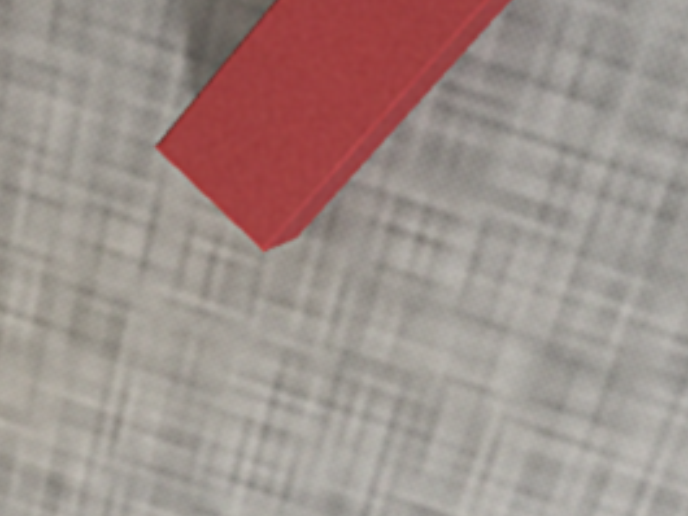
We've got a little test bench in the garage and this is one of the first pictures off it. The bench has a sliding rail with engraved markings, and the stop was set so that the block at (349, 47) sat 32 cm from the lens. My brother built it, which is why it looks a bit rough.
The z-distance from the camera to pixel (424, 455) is 37 cm.
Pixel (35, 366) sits 41 cm from the camera.
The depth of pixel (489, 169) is 35 cm.
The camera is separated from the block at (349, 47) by 32 cm.
